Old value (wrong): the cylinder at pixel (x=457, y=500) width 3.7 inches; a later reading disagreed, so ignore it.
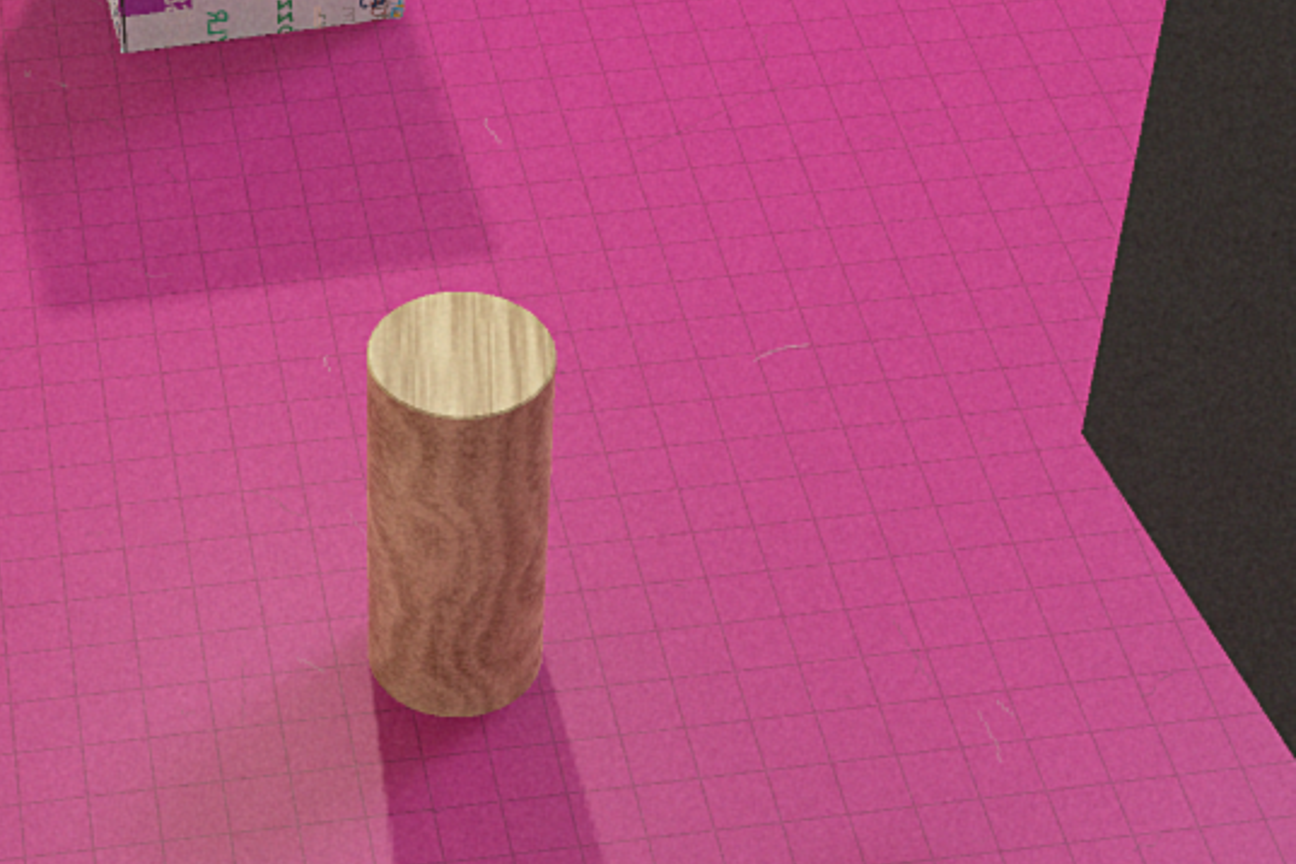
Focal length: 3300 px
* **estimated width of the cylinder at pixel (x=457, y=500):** 1.3 inches.
